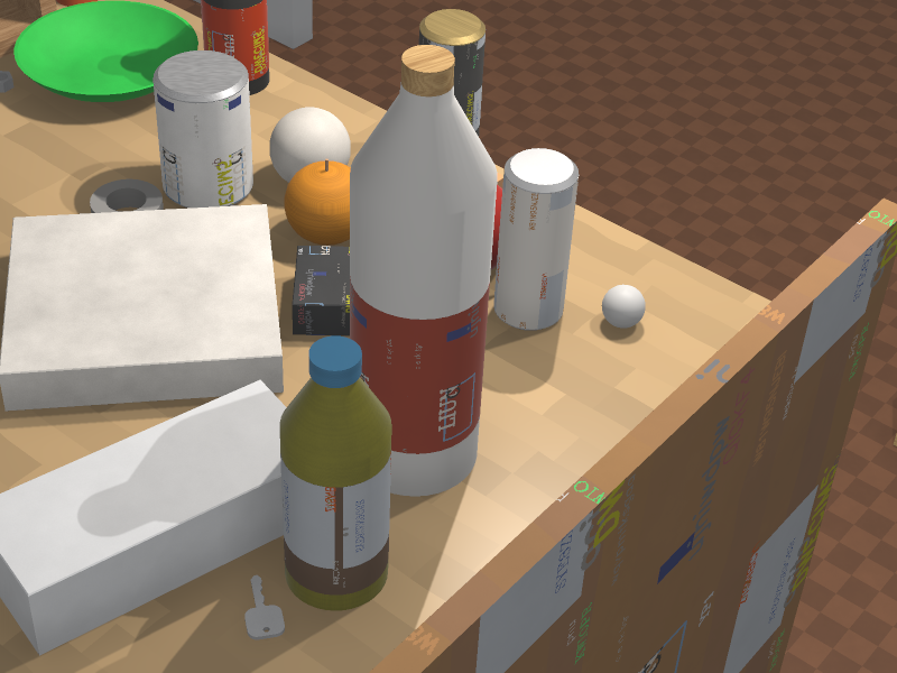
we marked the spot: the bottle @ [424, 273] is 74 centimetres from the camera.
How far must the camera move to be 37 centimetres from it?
That would be 37 centimetres.
